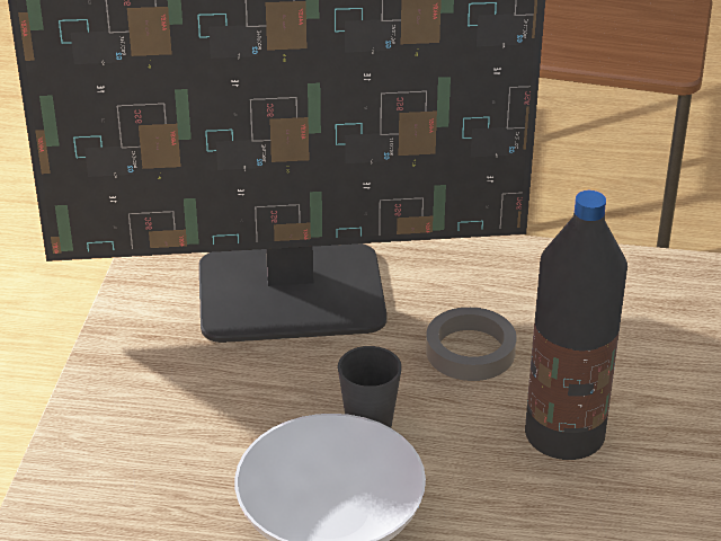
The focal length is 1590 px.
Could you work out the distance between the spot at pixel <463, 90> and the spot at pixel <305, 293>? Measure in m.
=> 0.32
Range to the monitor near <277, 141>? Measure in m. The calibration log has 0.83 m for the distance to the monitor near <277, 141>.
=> 0.83
